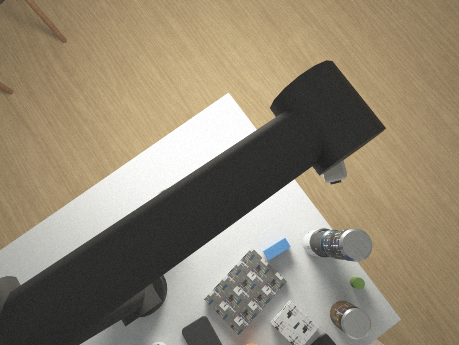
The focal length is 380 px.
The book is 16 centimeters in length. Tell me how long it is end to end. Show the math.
Physical span = 16.0 cm (as stated)
So the length is 16.0 cm.
